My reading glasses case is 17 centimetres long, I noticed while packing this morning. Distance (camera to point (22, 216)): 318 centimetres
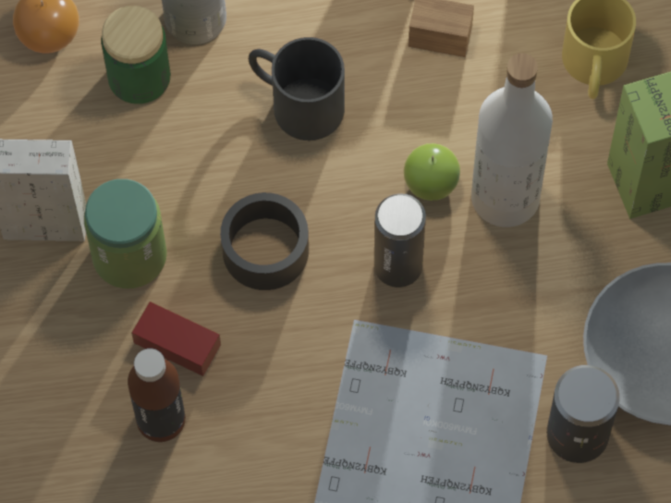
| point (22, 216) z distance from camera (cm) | 318 |
